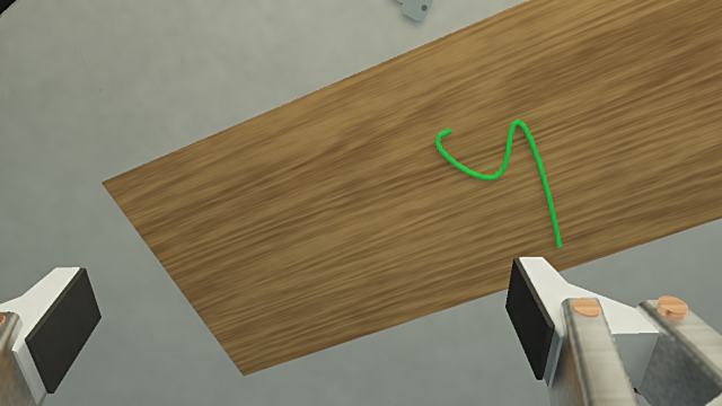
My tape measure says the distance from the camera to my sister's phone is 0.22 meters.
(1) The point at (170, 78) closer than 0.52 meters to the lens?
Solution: yes
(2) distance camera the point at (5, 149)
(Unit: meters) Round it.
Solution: The point at (5, 149) has a depth from the camera of 0.38 meters.
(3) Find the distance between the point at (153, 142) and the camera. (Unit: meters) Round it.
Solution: The point at (153, 142) has a depth from the camera of 0.38 meters.
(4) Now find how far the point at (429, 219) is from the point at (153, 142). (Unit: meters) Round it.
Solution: The Euclidean distance from the point at (153, 142) to the point at (429, 219) measures 0.22 meters.
